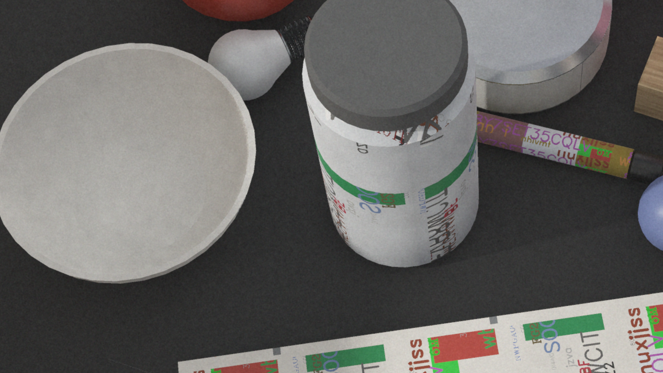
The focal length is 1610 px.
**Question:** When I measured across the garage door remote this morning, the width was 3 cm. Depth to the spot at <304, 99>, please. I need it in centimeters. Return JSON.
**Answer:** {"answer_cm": 74.2}

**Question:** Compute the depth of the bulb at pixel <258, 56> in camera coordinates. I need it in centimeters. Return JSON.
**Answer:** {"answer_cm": 72}

